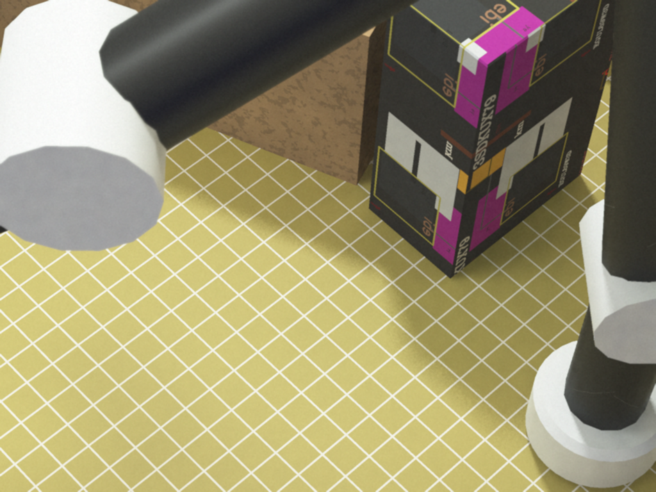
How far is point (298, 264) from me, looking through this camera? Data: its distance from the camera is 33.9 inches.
33.9 inches

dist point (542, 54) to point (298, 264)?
7.2 inches

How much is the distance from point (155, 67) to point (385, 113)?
13.9 inches

